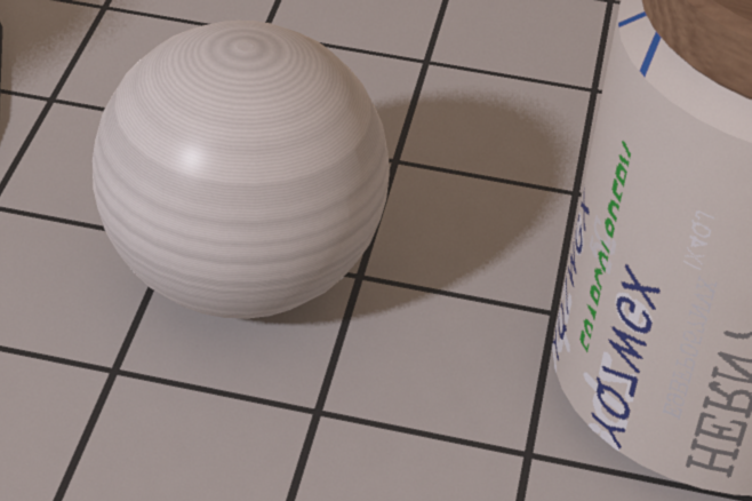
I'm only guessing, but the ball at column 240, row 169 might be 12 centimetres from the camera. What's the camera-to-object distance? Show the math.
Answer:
Physical span ~ 6.5 cm
Edge pixels: (108, 103), (372, 235)
Apparent span = sqrt((372 - 108)**2 + (235 - 103)**2) = 295 px
Focal length ~ 1780 px
Distance = focal length * physical span / apparent span = 1780 * 6.5 / 295 = 39.2 cm
